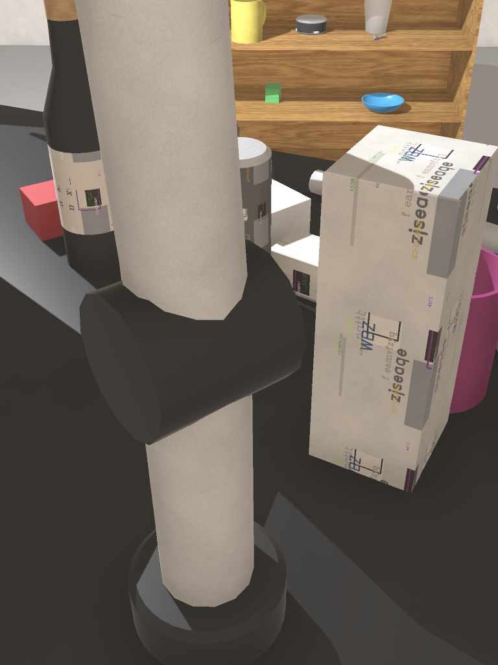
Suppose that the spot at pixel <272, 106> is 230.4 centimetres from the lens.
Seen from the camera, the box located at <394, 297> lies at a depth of 42.9 centimetres.
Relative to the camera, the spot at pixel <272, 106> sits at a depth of 230.4 centimetres.
